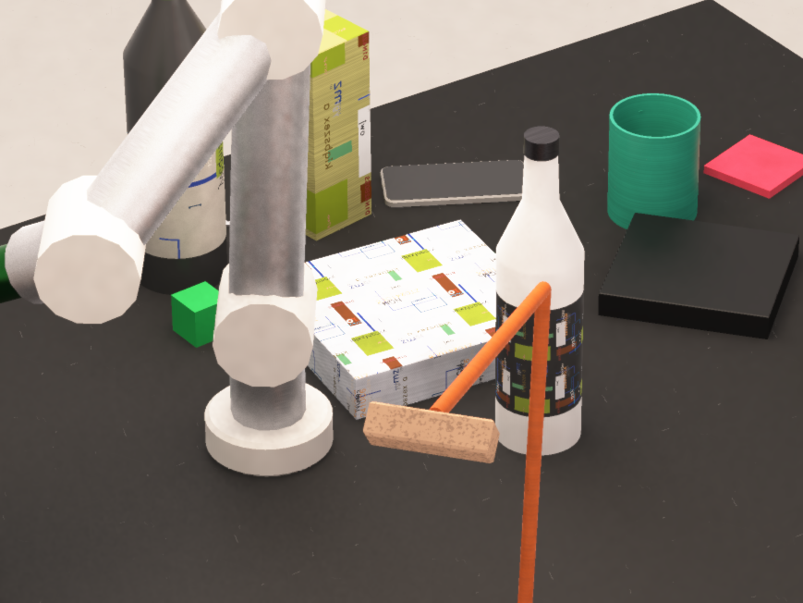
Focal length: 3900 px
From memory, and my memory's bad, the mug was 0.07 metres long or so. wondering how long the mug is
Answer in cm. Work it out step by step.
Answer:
Distance from the camera ~ 372.6 cm
Edges: (652, 213), (655, 93)
Size in the image = sqrt((655 - 652)**2 + (213 - 93)**2) = 120 px
Physical size = distance from the camera * size in the image / focal length = 372.6 * 120 / 3900 = 11.5 cm
